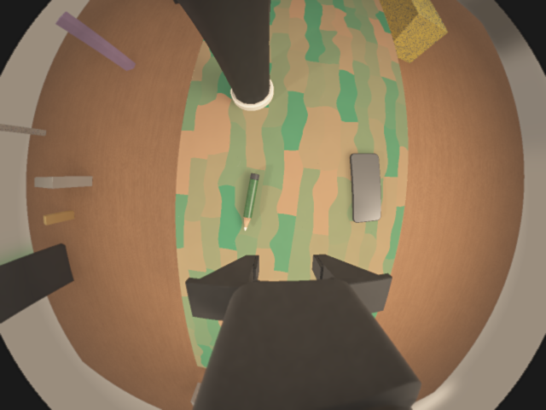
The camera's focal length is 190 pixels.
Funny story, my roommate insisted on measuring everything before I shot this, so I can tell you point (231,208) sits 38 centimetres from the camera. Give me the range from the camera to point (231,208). 38 centimetres.
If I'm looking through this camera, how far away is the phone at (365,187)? 36.3 centimetres.
